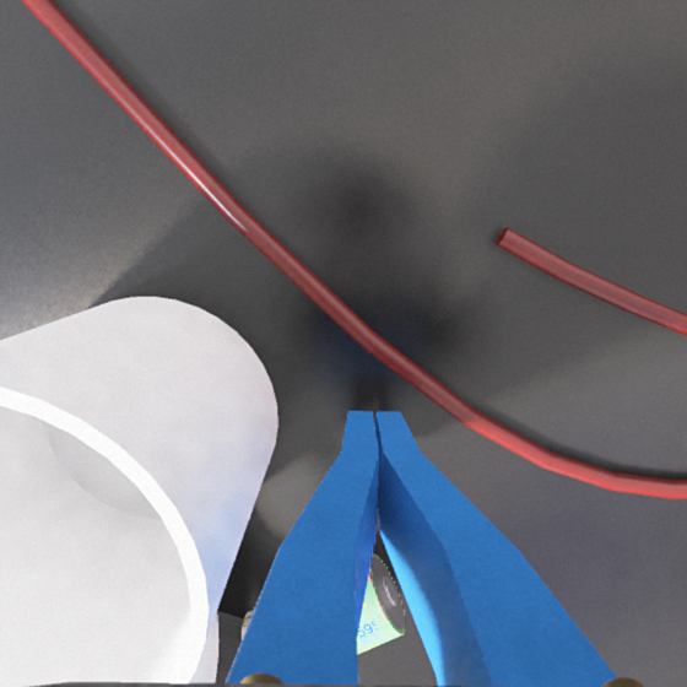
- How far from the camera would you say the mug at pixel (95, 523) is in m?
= 0.158
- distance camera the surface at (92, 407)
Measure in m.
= 0.082
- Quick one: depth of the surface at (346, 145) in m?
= 0.14
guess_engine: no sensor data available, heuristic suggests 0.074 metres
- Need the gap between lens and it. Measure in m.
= 0.14
